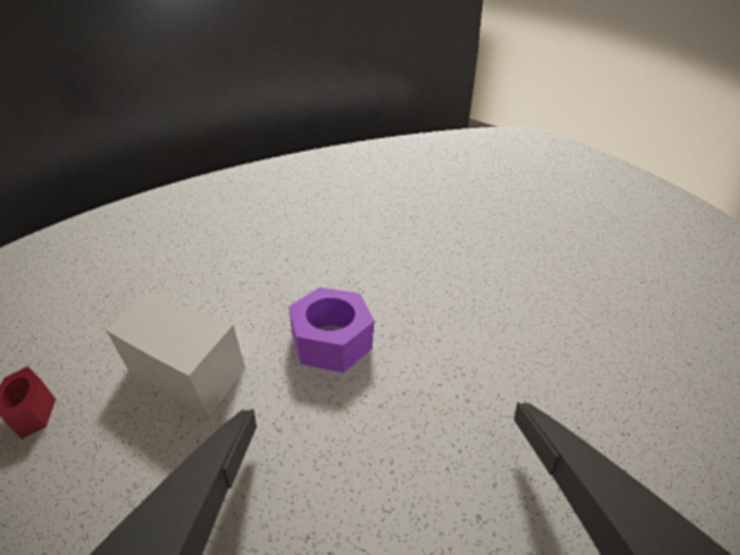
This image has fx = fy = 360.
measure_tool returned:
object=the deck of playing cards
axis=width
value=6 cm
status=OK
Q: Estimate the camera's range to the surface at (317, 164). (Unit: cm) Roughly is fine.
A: Relative to the camera, the surface at (317, 164) sits at a depth of 42 cm.
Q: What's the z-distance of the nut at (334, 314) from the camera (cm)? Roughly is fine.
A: Relative to the camera, the nut at (334, 314) sits at a depth of 19 cm.
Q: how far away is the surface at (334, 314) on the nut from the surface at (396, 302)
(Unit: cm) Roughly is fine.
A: A straight line from the surface at (334, 314) on the nut to the surface at (396, 302) would be 4 cm long.
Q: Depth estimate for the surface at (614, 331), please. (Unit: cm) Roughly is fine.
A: The surface at (614, 331) is at a depth of 20 cm.
